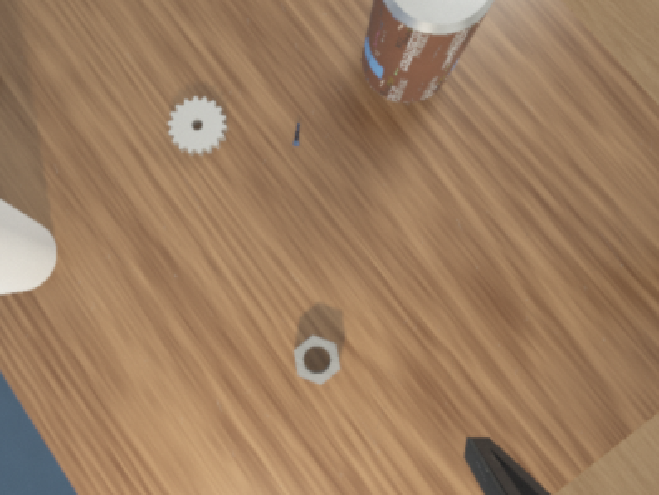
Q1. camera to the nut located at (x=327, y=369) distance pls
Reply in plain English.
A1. Roughly 37.7 cm from the viewpoint.

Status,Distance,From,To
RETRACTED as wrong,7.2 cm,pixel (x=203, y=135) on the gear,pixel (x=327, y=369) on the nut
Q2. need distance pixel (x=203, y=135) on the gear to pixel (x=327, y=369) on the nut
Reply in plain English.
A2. Straight line: 21.3 cm.

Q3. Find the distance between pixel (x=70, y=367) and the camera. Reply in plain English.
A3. Looks like 38.2 cm.

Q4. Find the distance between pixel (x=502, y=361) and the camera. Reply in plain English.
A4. Depth: 40.2 cm.

